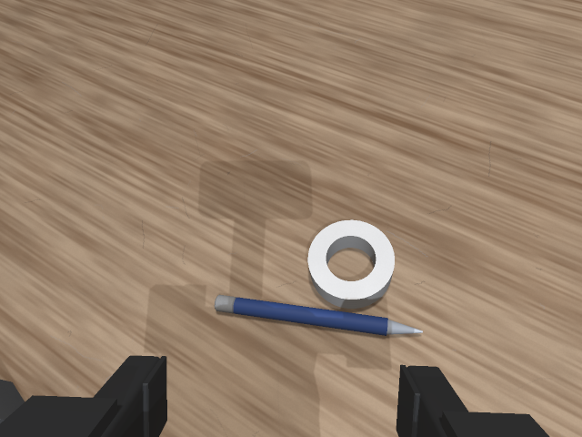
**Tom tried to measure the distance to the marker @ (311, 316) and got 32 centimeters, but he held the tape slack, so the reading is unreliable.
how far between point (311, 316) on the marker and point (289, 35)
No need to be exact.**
28 centimeters

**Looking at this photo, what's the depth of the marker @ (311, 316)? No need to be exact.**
27 centimeters

